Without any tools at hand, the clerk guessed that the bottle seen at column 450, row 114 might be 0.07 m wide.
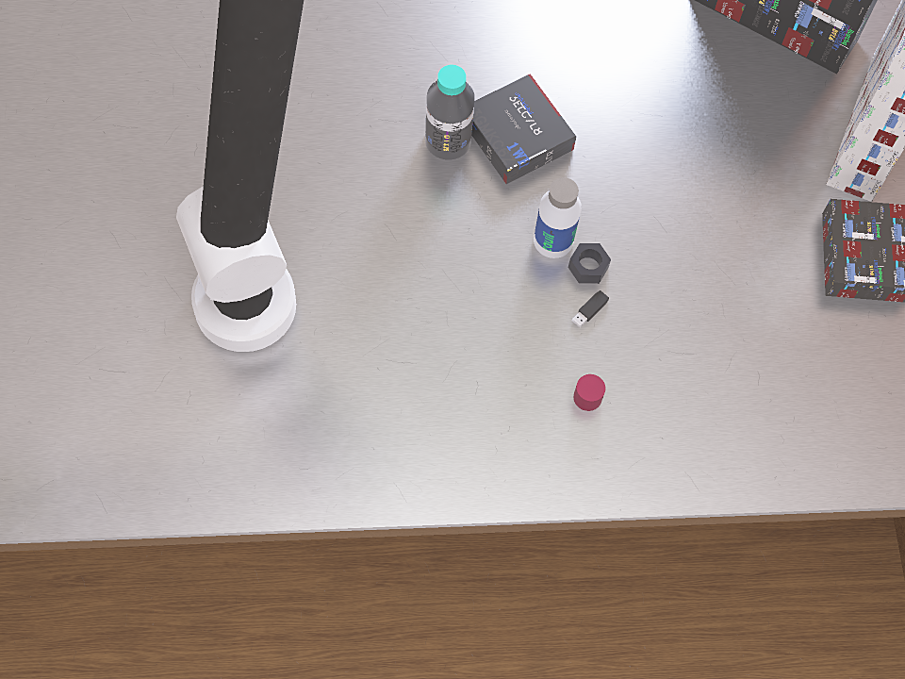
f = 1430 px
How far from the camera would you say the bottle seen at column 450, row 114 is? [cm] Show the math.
True span ≈ 5.0 cm
Edges: (426, 110), (472, 114)
Apparent span = √((472 − 426)² + (114 − 110)²) = 46 px
Depth = focal length × true span / apparent span = 1430 × 5.0 / 46 = 155.4 cm
